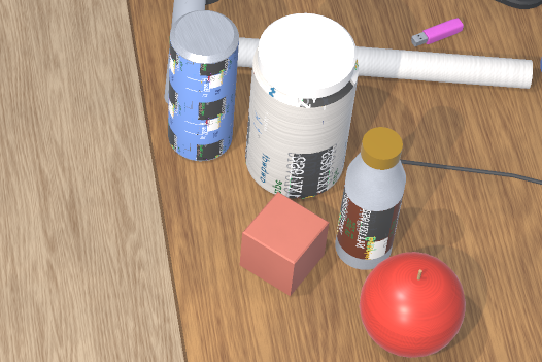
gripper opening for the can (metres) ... 0.05
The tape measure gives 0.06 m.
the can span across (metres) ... 0.06
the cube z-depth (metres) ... 1.58
